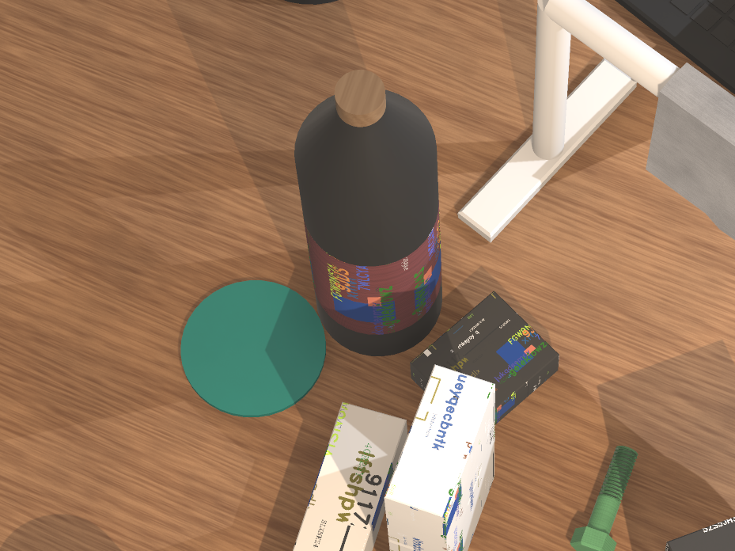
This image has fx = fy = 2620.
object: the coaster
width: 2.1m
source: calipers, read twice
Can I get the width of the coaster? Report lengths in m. About 0.1m, going by the photo. Is 2.1m a typo?
